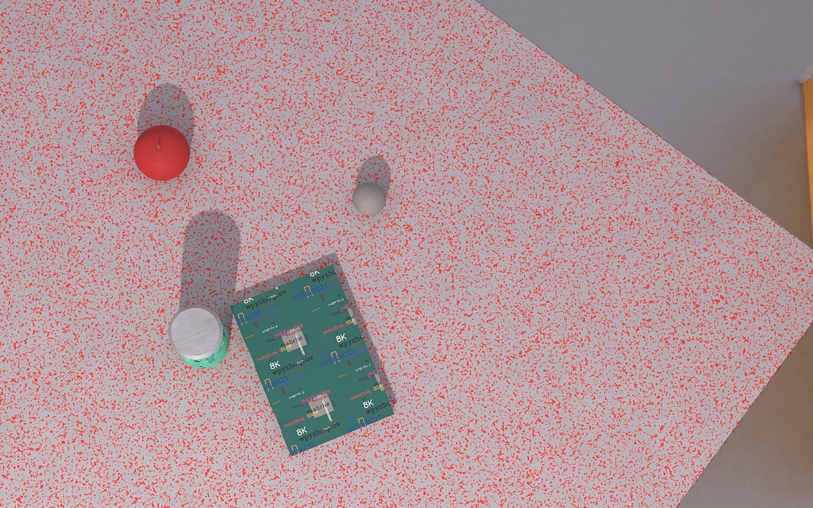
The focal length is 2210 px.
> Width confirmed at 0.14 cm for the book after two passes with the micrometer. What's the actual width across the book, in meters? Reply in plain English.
That 0.14 cm doesn't fit this picture. I'd estimate 0.14 m.
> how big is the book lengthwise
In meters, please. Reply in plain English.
0.2 m.
